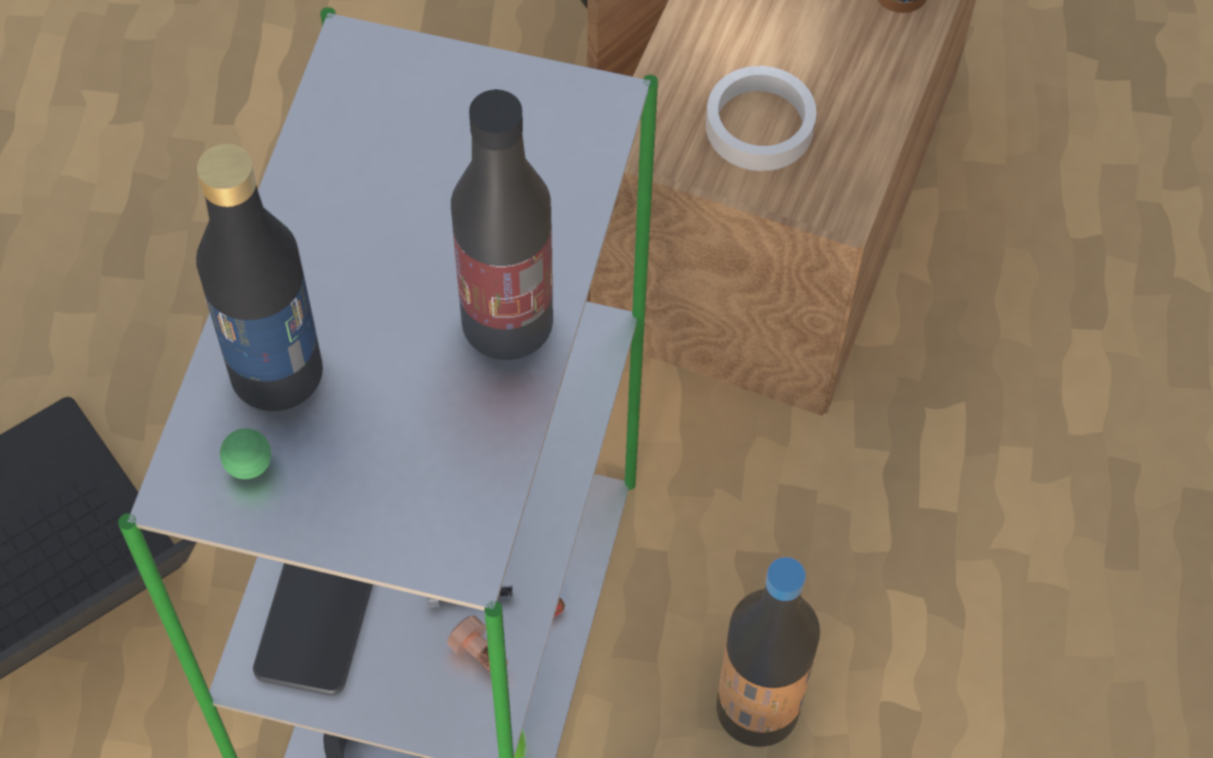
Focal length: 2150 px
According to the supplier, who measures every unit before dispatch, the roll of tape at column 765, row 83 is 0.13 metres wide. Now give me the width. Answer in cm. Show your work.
Physical span = 13.0 cm (from the question)
No estimate is needed, so the answer is 13.0 cm.
